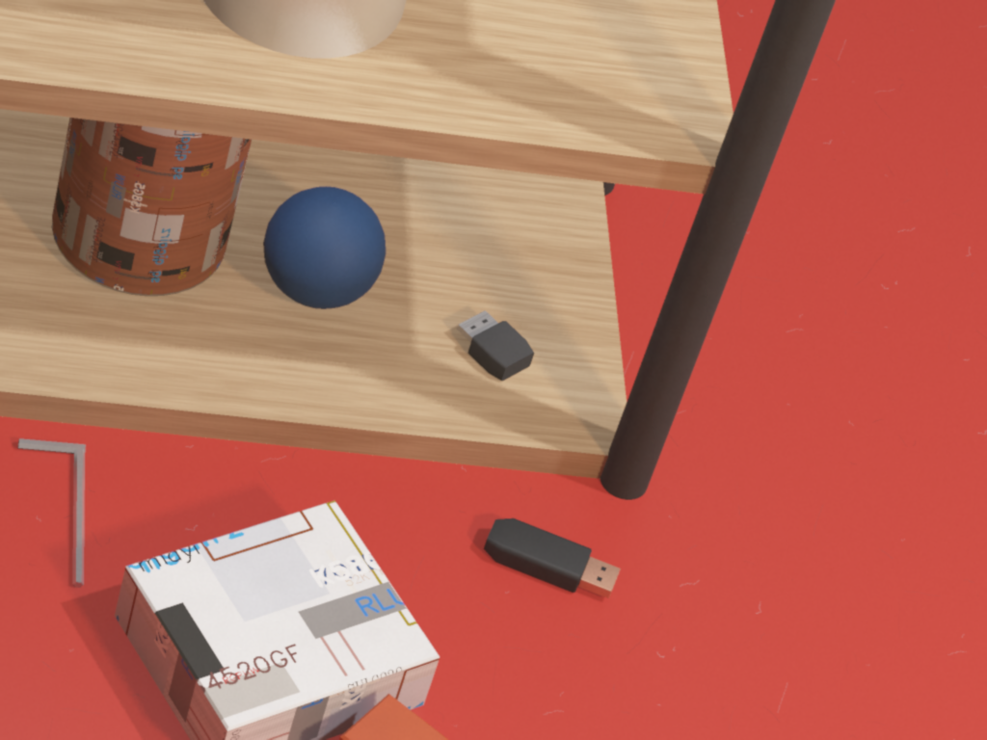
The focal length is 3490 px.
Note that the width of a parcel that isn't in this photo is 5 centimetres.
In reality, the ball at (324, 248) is 4 centimetres wide.
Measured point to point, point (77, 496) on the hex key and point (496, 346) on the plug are 17 centimetres apart.
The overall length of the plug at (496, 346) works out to 3 centimetres.
